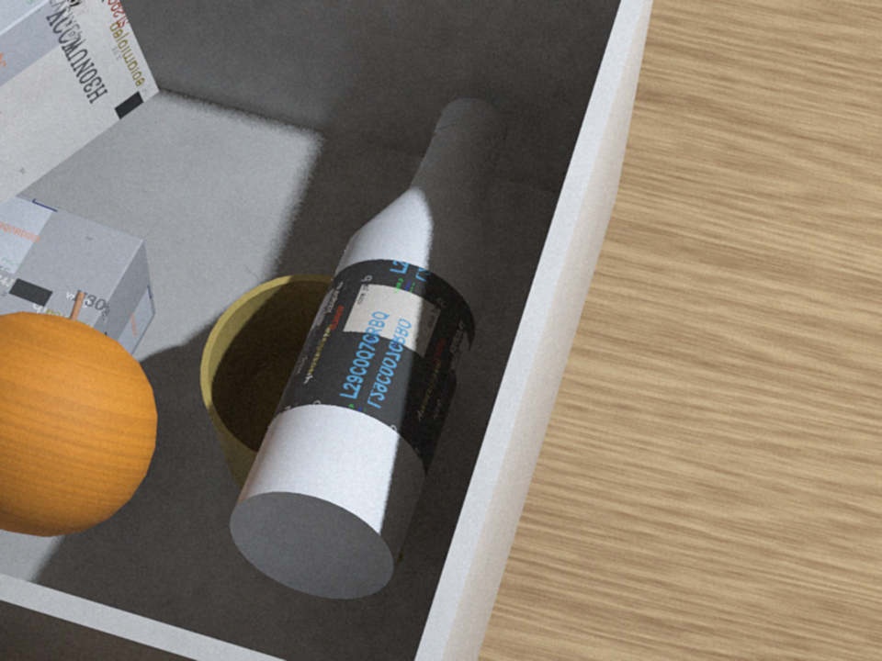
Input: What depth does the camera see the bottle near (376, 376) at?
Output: ~659mm.
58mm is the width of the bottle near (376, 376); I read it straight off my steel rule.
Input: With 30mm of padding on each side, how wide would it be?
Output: 118mm.
